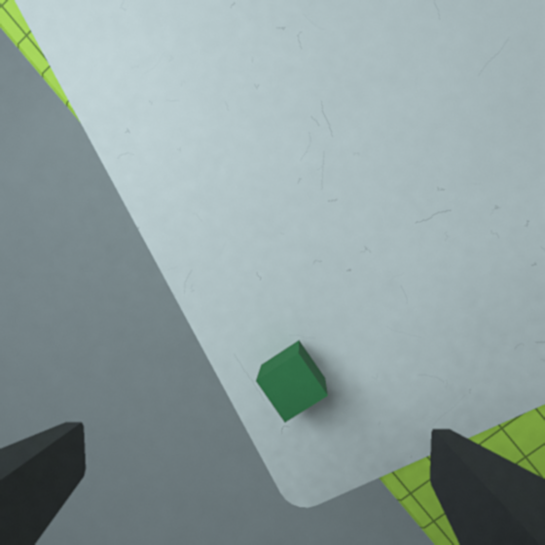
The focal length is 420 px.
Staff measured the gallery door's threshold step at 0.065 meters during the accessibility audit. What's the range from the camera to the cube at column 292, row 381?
0.19 meters
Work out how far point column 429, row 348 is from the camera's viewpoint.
0.207 meters
